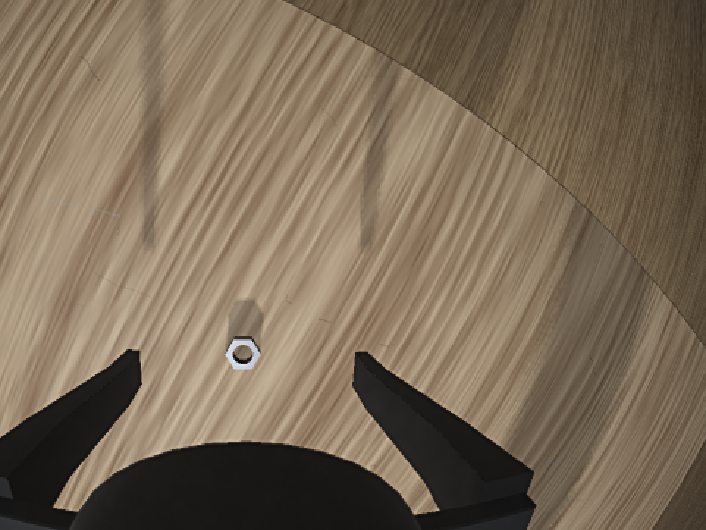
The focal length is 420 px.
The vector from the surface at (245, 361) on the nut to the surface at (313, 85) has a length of 0.122m.
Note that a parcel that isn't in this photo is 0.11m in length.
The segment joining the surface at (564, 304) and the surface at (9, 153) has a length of 0.289m.
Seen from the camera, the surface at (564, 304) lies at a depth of 0.214m.
